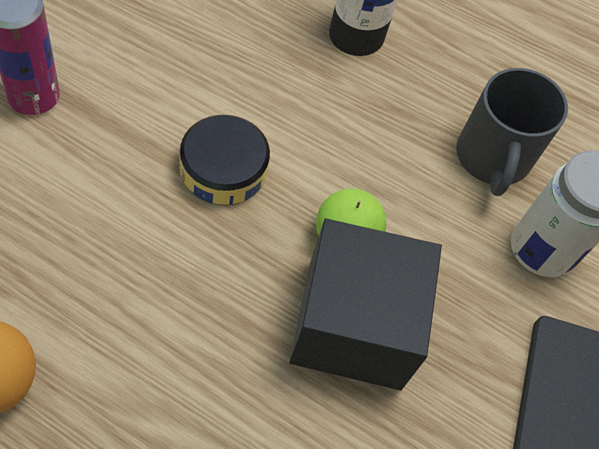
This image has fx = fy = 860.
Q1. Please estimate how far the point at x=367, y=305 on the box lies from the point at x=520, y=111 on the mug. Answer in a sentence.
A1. It comes to 11.9 inches.

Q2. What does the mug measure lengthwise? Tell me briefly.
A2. 4.4 inches, roughly.

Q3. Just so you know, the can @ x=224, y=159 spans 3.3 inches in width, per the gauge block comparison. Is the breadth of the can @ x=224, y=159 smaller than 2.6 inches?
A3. No.

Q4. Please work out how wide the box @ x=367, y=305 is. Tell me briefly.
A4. 4 inches

